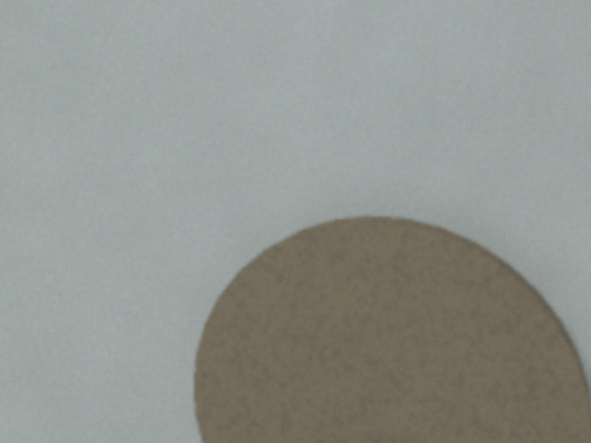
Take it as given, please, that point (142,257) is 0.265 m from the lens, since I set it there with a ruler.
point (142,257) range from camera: 0.265 m
